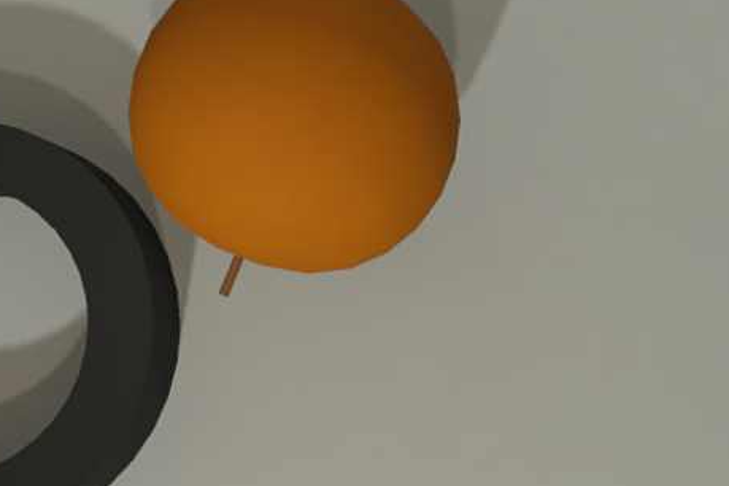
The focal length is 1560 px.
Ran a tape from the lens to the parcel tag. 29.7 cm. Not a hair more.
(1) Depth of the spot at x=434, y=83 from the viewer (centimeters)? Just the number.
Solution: 36.7
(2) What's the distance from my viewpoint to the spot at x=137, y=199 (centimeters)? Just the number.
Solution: 43.7
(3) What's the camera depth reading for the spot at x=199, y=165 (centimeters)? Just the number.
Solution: 35.7
